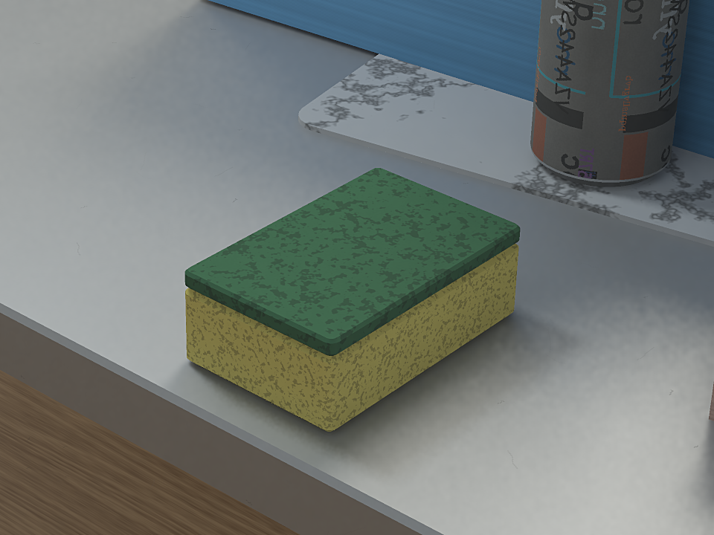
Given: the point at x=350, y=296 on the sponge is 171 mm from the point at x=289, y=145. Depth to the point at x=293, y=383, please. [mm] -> The point at x=293, y=383 sits 602 mm from the camera.
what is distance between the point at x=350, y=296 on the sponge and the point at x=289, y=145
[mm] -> The segment joining the point at x=350, y=296 on the sponge and the point at x=289, y=145 has a length of 171 mm.
